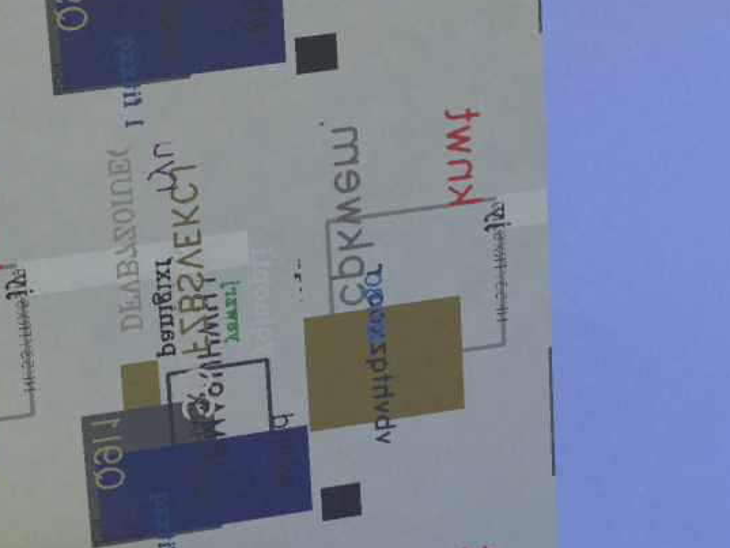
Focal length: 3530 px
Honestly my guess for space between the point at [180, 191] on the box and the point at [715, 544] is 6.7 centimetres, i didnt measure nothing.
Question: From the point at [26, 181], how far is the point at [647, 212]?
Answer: 39.1 centimetres.

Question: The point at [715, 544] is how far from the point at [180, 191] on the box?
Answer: 20.4 centimetres.

